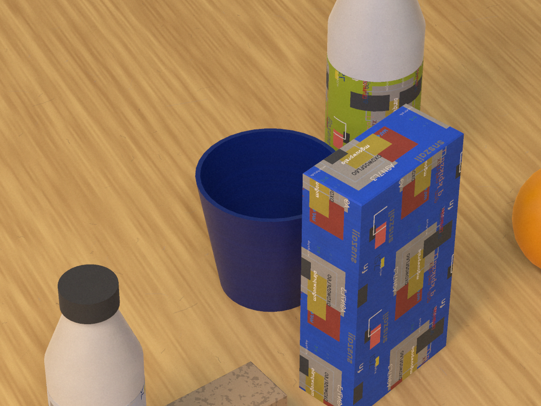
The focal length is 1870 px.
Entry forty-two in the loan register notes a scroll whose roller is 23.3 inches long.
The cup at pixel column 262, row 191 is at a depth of 46.1 inches.
